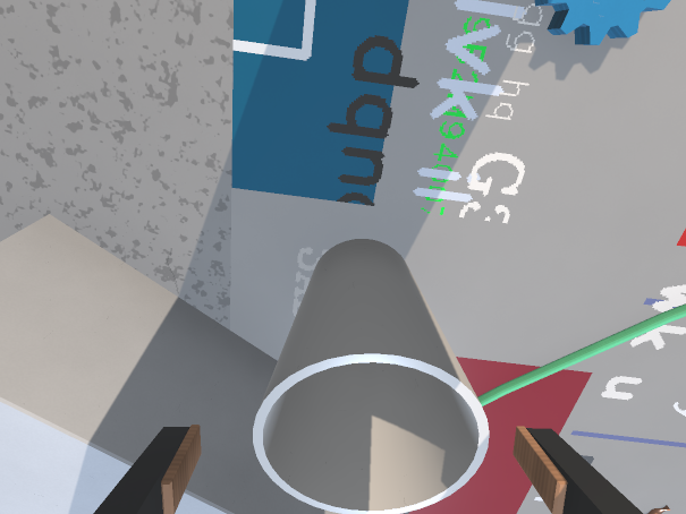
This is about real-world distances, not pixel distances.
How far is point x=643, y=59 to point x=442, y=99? 7.7 cm
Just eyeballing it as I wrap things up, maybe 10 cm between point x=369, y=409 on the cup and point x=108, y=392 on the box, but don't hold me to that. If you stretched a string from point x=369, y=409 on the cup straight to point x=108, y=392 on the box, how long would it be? 10.2 cm
